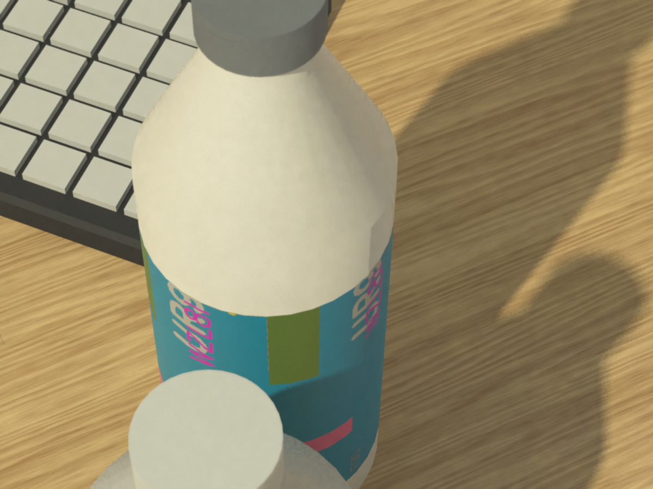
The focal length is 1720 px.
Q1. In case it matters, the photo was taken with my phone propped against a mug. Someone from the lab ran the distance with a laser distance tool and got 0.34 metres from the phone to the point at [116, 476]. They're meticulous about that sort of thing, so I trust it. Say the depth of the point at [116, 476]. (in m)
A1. 0.34 metres

